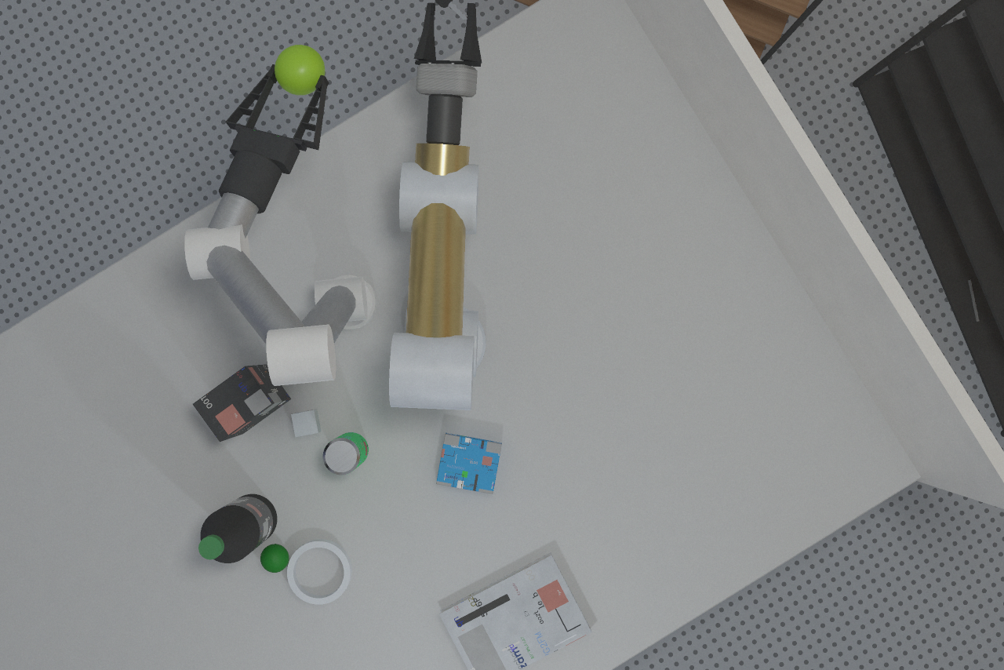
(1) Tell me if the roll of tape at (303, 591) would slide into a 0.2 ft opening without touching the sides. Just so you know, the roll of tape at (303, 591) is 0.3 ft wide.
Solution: no
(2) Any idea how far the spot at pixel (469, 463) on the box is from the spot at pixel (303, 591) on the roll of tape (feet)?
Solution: Straight line: 1 ft.
